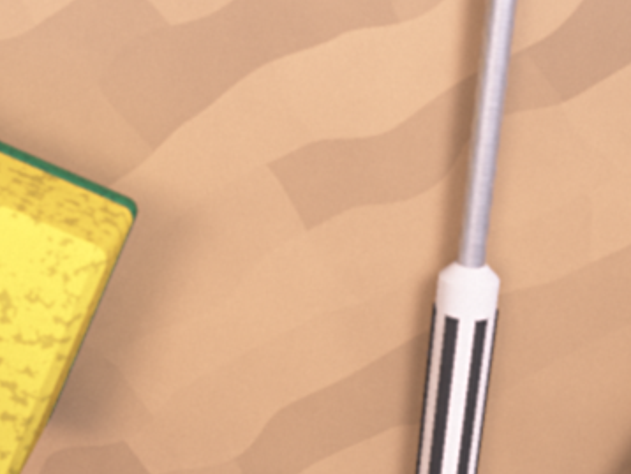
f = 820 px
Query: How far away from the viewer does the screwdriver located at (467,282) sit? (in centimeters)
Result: The camera is 16.8 centimeters from the screwdriver located at (467,282).
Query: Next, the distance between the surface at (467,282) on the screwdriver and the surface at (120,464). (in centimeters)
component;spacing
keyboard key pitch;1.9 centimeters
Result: 9.3 centimeters
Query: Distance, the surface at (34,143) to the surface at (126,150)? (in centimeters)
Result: 1.9 centimeters
